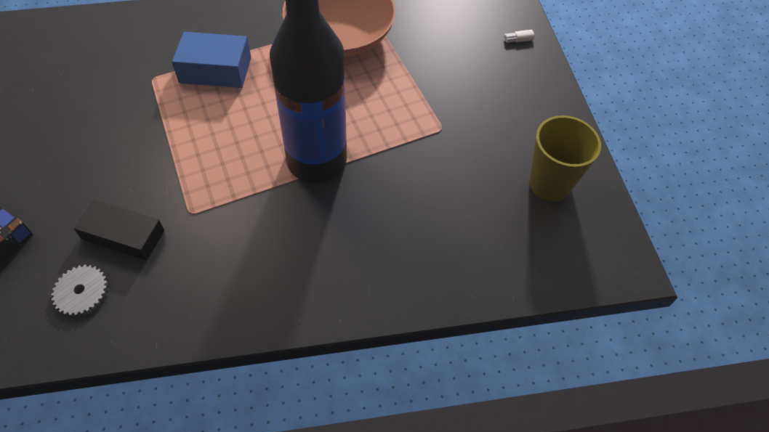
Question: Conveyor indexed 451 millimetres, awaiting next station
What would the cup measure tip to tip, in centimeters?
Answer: 10 cm

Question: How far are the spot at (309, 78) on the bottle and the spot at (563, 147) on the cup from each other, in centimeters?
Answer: 32.8 cm

